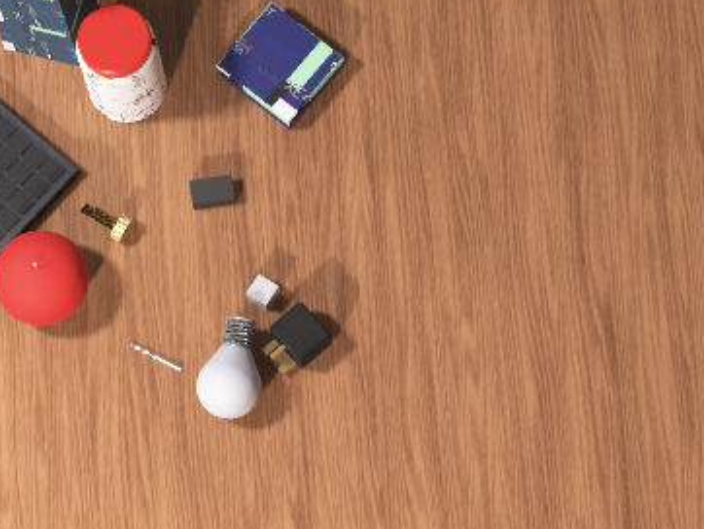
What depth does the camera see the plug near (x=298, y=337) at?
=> 3.22 m
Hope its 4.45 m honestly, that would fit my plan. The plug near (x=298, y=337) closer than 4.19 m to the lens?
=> yep
